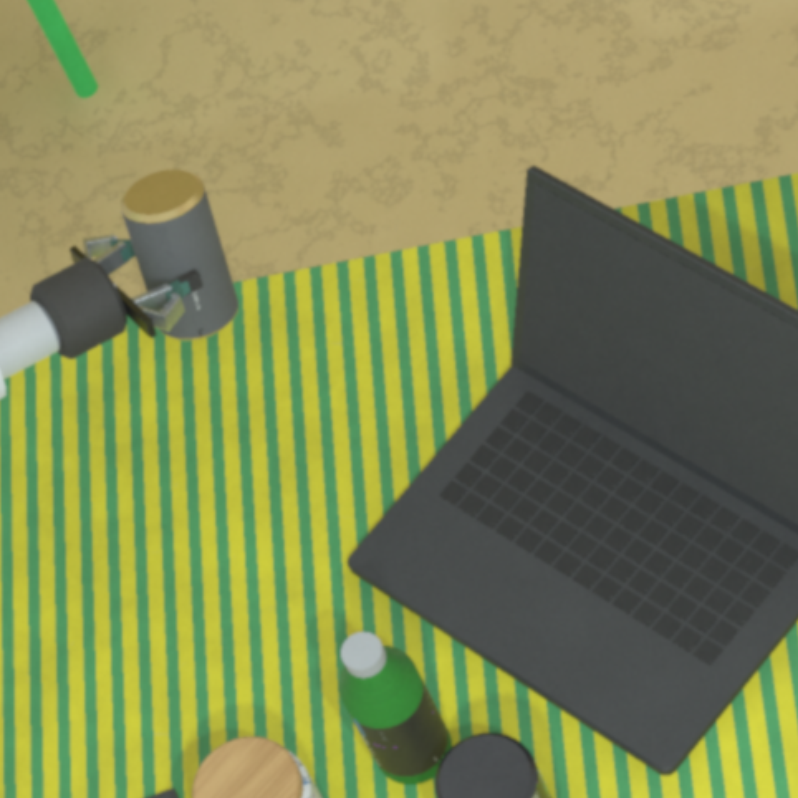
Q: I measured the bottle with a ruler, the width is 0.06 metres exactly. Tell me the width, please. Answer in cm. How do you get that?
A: Real size = 6.0 cm (given)
No estimate is needed, so the answer is 6.0 cm.
